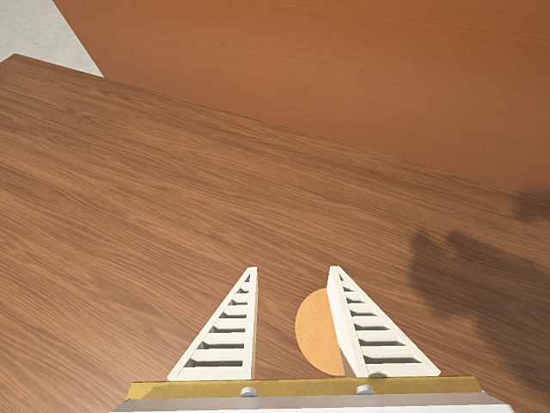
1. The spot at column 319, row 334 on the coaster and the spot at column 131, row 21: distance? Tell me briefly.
Somewhere around 35.2 in.
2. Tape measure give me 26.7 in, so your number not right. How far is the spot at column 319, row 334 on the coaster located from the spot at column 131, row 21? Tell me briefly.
Using the given value, 26.7 in.
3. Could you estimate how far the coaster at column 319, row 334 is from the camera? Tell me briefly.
9.8 in.
